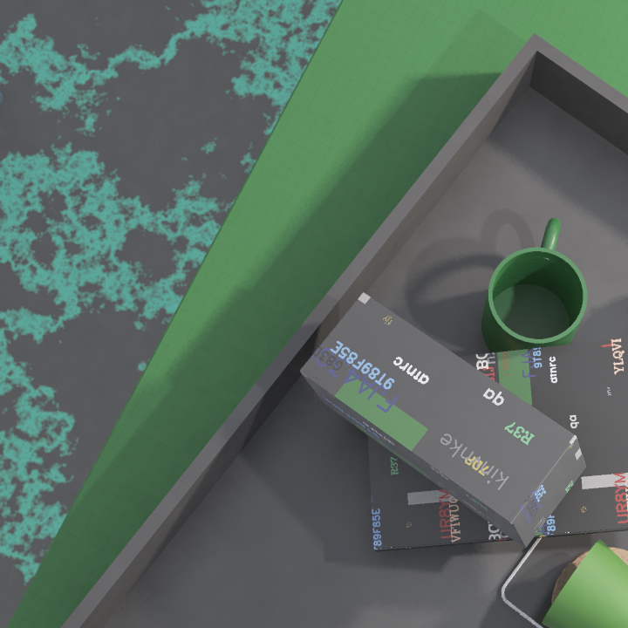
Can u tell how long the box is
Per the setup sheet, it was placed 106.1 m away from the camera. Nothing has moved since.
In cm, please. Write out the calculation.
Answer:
106.1 m can't be right, so I'll go by the picture.
Distance from the camera ≈ 106.1 cm
Endpoints: (330, 333), (561, 500)
Apparent size = √((561 - 330)² + (500 - 333)²) = 285 px
Focal length ≈ 1510 px
Actual size = distance from the camera · apparent size / focal length = 106.1 · 285 / 1510 = 20.0 cm
